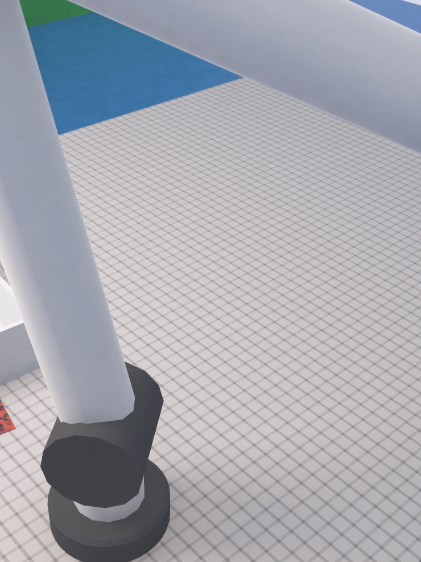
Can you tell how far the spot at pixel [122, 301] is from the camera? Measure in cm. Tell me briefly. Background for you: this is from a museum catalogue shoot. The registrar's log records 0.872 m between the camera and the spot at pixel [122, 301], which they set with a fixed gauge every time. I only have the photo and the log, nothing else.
Based on your figure, 87.2 centimeters.
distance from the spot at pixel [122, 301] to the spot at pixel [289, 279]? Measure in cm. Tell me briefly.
Straight line: 19.3 centimeters.
